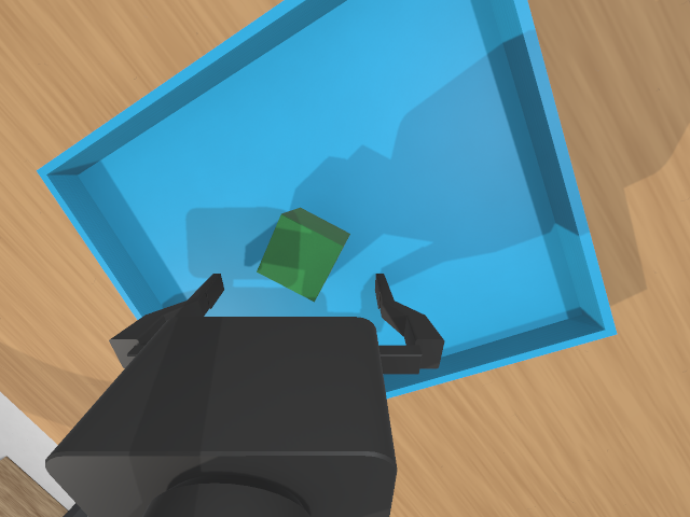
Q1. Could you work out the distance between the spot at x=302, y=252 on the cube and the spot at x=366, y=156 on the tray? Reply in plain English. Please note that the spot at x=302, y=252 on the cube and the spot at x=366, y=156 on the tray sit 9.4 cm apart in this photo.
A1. Straight line: 9.4 cm.

